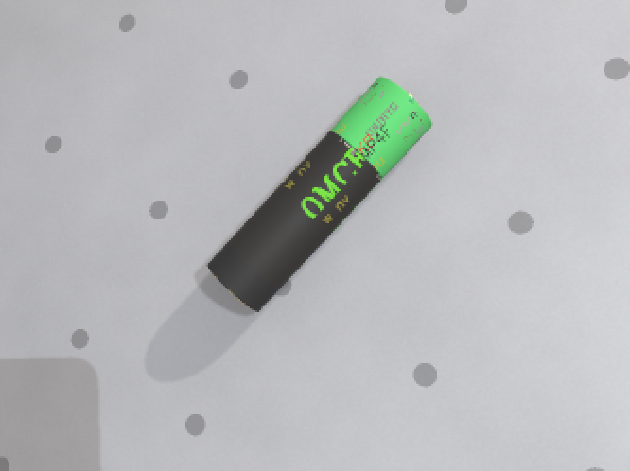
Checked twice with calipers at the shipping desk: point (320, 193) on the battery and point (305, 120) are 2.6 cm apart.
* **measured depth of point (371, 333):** 15.1 cm
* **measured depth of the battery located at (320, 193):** 14.6 cm
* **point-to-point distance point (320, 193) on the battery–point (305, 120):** 2.6 cm
